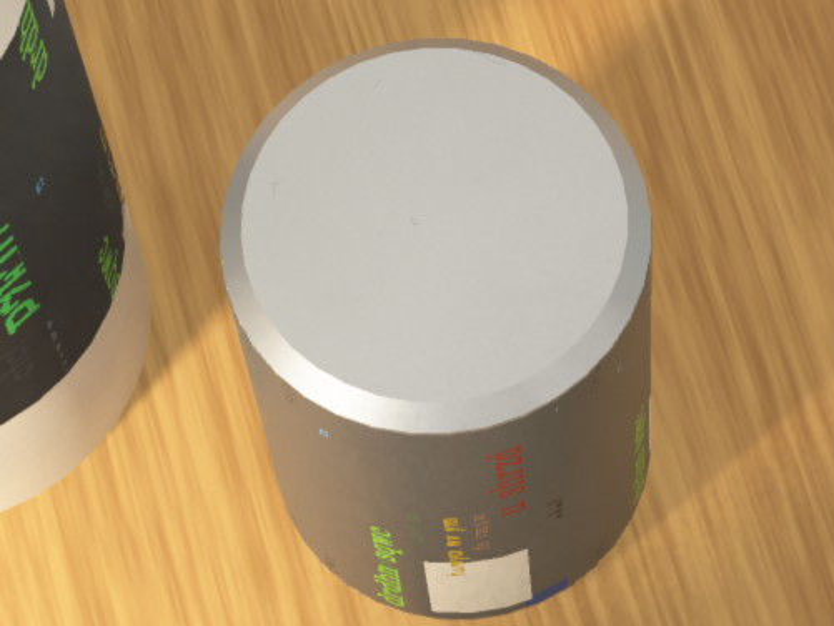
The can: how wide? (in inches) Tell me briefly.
The can measures 2.9 inches across.
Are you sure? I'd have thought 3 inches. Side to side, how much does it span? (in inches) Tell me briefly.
The can measures 2.9 inches across.
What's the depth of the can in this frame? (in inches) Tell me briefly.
The can has a depth from the camera of 25 inches.
